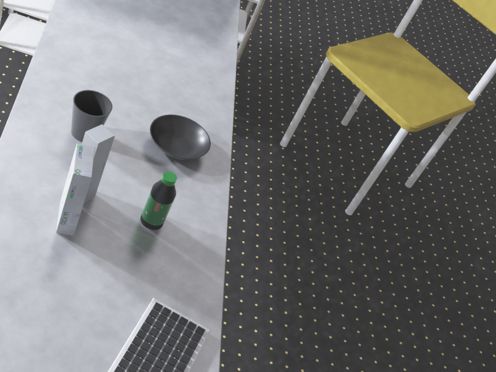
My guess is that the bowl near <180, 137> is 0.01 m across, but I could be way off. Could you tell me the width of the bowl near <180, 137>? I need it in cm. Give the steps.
Distance: about 187.1 cm
Edge pixels: (150, 125), (209, 149)
Size in pixels = sqrt((209 - 150)^2 + (149 - 125)^2) = 64 px
Focal length: about 770 px
Physical size = distance * size in pixels / focal length = 187.1 * 64 / 770 = 15.6 cm
